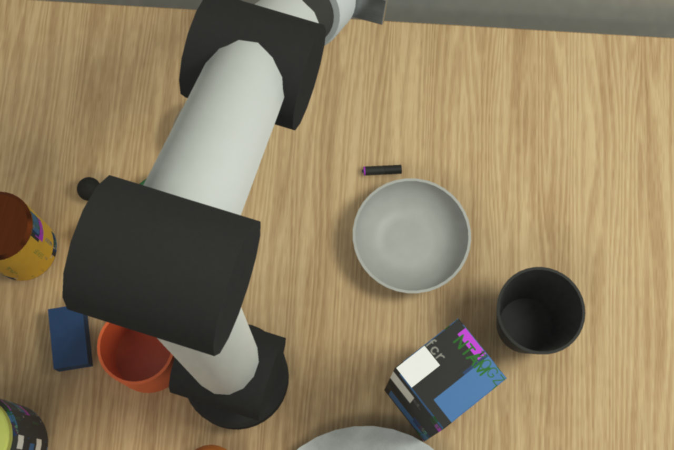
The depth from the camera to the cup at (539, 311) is 1180 mm.
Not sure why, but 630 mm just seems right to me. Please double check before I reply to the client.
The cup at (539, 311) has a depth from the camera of 1180 mm.
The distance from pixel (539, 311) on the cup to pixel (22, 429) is 563 mm.
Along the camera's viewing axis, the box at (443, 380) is 964 mm out.
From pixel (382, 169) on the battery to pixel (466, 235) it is 124 mm.
